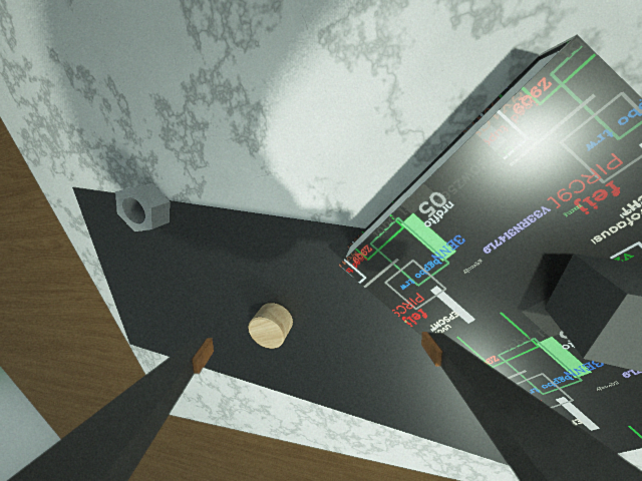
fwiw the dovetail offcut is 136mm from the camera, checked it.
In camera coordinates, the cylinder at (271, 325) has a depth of 234mm.
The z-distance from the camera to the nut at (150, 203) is 225mm.
